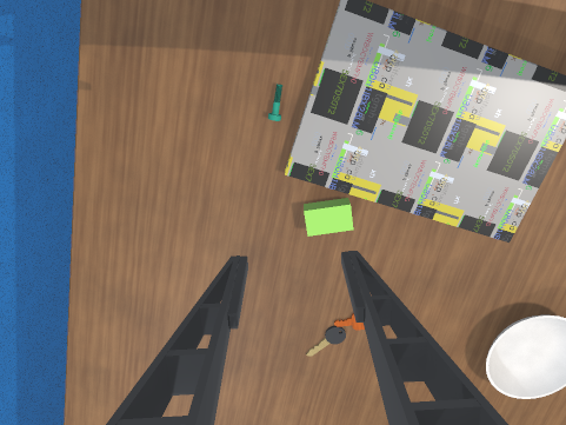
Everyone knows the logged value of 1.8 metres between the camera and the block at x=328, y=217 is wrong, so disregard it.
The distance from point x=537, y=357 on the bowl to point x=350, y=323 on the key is 0.22 metres.
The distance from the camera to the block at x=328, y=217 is 0.378 metres.
